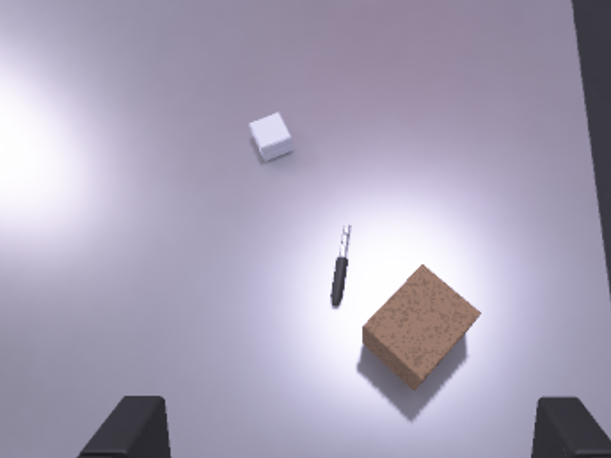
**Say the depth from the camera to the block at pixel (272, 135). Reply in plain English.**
46 cm.

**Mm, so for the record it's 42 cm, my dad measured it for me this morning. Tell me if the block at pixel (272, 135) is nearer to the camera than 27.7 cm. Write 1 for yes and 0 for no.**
0

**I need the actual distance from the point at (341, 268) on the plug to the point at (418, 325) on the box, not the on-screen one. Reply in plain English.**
It comes to 8.4 cm.

